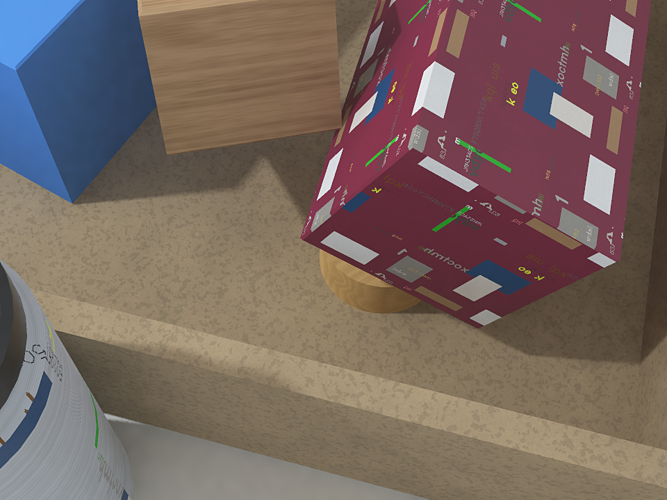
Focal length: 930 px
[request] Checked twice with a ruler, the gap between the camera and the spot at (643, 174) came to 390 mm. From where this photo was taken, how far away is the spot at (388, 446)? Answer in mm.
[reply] 287 mm
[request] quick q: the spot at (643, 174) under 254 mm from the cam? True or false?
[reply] false
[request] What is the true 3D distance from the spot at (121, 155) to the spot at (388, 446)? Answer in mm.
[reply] 177 mm
